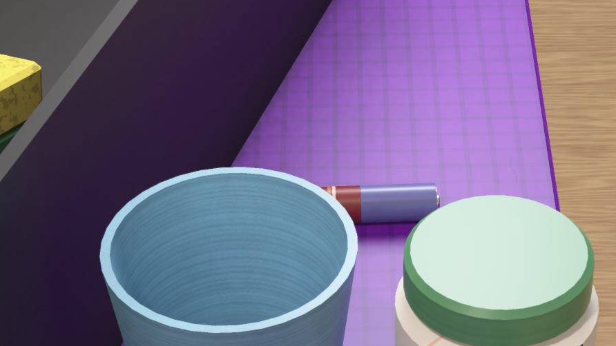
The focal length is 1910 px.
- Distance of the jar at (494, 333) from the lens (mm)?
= 536
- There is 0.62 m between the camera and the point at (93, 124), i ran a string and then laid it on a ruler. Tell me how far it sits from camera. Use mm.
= 620
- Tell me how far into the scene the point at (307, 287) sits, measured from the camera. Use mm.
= 621
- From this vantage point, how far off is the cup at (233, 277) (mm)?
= 630
